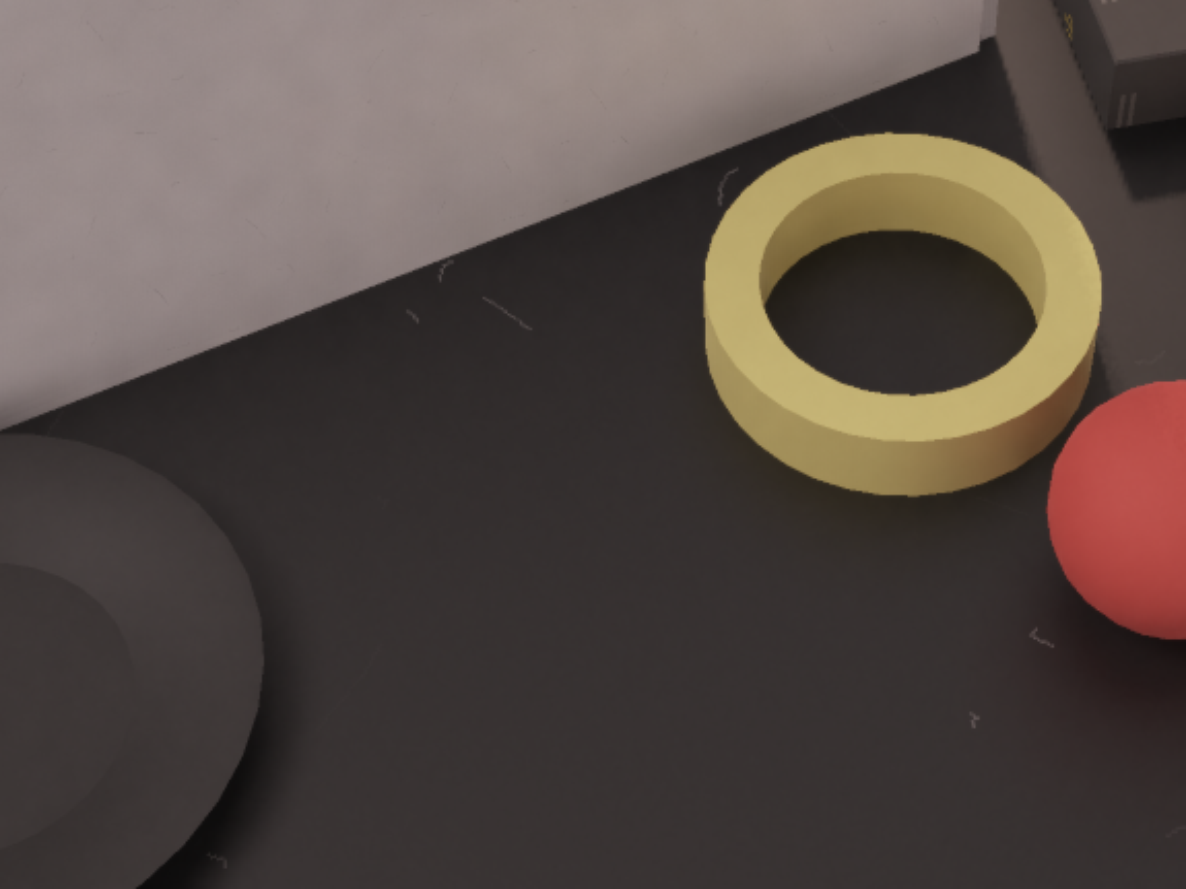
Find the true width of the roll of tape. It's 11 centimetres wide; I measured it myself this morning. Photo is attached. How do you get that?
Physical size = 11.0 cm (given)
There's nothing to calculate: the width is 11.0 cm.
